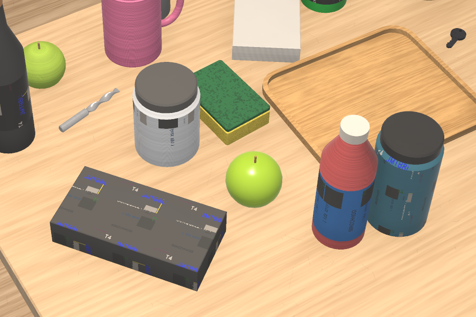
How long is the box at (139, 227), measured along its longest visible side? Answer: Around 18 centimeters.
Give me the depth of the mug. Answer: Around 137 centimeters.
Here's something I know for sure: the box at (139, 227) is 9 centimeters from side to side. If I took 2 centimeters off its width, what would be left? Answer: 7 centimeters.
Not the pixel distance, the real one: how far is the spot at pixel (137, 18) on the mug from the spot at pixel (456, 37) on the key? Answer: Around 42 centimeters.
